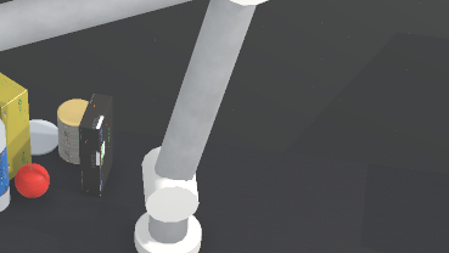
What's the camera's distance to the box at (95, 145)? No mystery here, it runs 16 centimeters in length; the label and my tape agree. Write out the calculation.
Actual size ≈ 16.0 cm (as stated)
Edges: (95, 94), (95, 196)
Apparent size = 196 - 94 = 102 px
Focal length ≈ 1440 px
Distance from the camera = focal length · actual size / apparent size = 1440 · 16.0 / 102 = 225.9 cm
